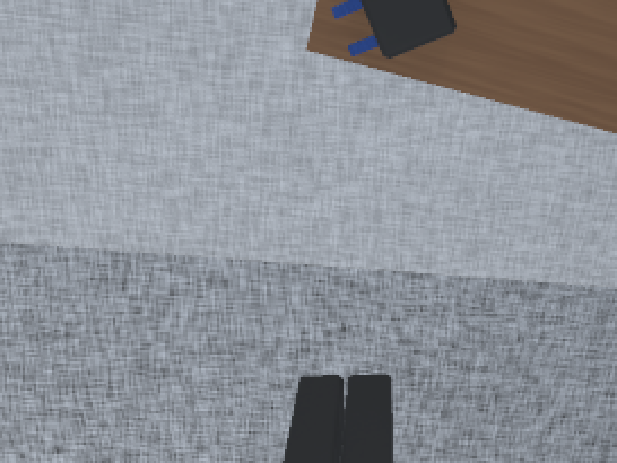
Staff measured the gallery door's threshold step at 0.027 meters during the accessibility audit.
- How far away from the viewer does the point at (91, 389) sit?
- 1.295 meters.
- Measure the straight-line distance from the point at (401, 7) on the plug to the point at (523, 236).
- 0.168 meters.
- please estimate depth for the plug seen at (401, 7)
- 0.356 meters.
